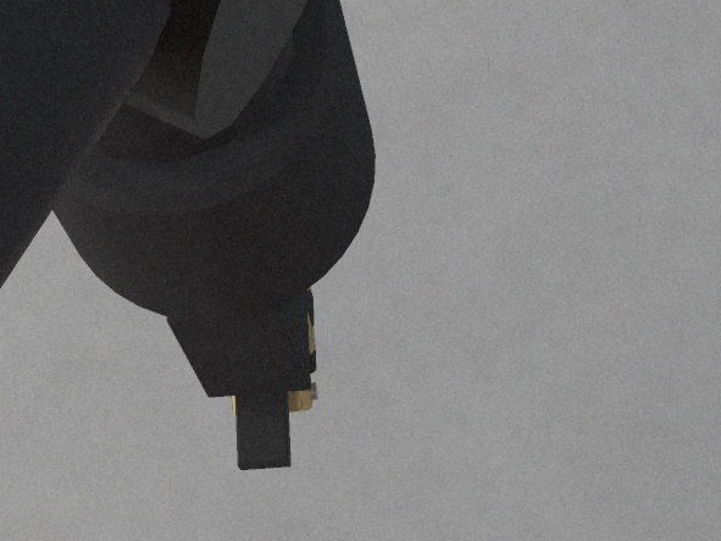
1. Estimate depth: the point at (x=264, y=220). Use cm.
Around 50.8 centimeters.
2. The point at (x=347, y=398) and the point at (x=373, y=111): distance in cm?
Estimated: 11.3 centimeters.
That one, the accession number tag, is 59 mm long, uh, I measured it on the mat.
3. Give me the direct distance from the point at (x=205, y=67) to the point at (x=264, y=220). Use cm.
My estimate is 10.1 centimeters.
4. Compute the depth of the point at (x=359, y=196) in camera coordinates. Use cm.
Somewhere near 54.6 centimeters.
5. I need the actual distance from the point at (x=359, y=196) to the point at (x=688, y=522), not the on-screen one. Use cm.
About 36.2 centimeters, straight-line.
